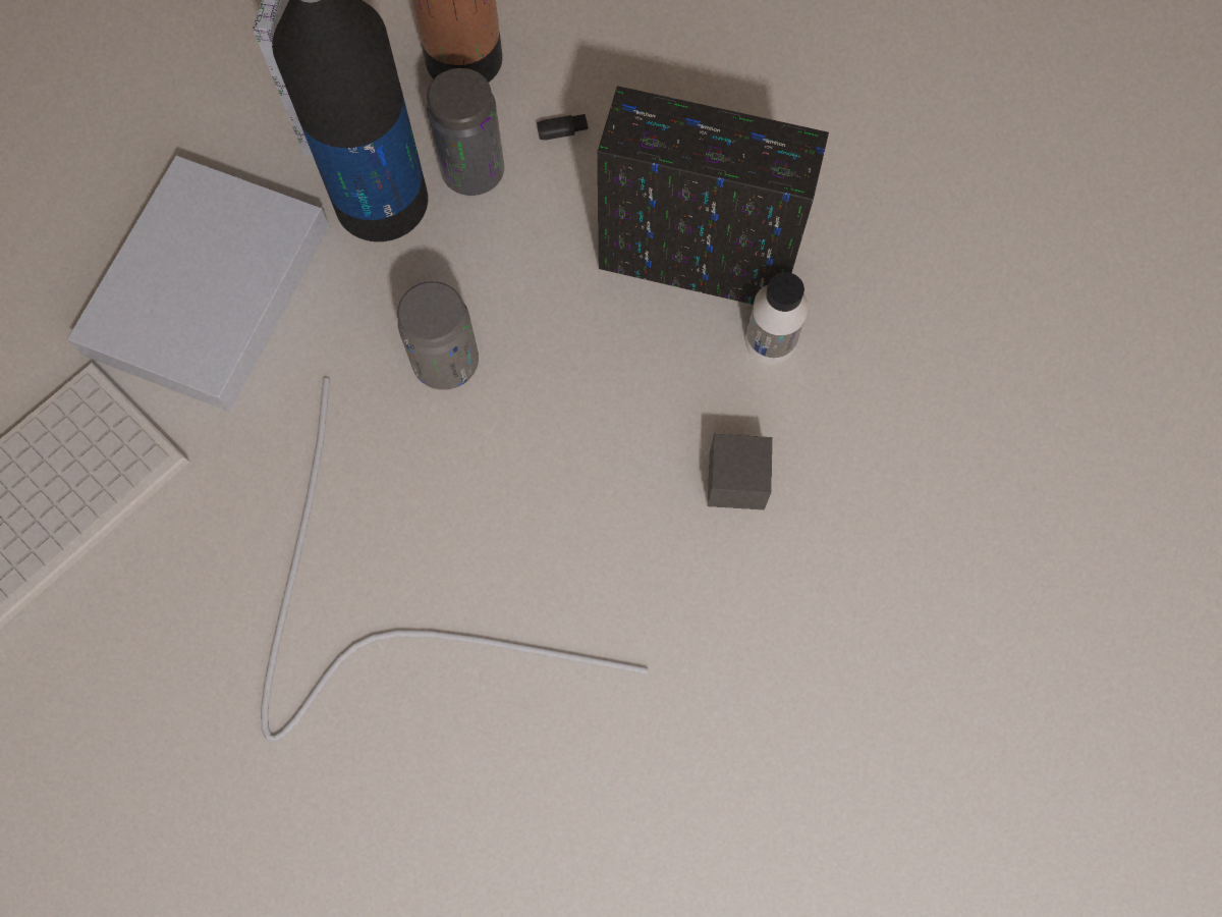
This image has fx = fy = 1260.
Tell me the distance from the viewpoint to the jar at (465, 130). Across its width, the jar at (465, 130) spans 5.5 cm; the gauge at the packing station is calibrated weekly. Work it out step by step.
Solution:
Real size = 5.5 cm (as stated)
Edges: (433, 138), (498, 125)
Apparent size = sqrt((498 - 433)**2 + (138 - 125)**2) = 66 px
Depth = focal length * real size / apparent size = 1260 * 5.5 / 66 = 105.0 cm
